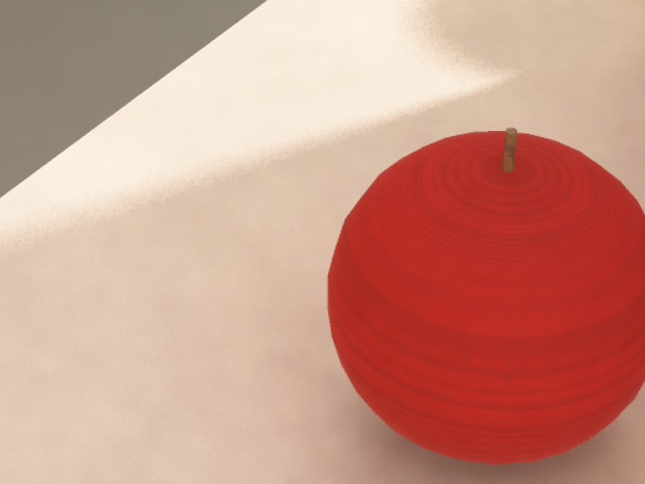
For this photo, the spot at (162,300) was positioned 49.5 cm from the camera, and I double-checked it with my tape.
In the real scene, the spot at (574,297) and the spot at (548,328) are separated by 1 cm, point to point.
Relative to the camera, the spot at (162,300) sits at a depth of 49.5 cm.
